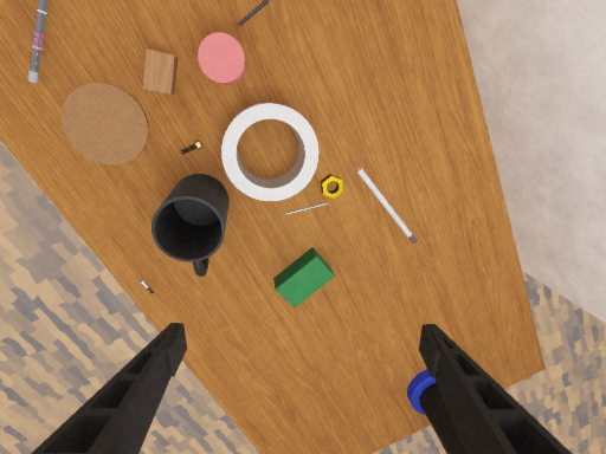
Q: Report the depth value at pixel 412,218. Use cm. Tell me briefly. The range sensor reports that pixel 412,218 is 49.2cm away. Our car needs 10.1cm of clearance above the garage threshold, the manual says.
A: 49.2cm from the camera.
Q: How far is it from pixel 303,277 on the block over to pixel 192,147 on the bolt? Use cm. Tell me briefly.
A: I get 21.3cm.
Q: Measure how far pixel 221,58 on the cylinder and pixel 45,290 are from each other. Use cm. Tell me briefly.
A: It comes to 115.4cm.
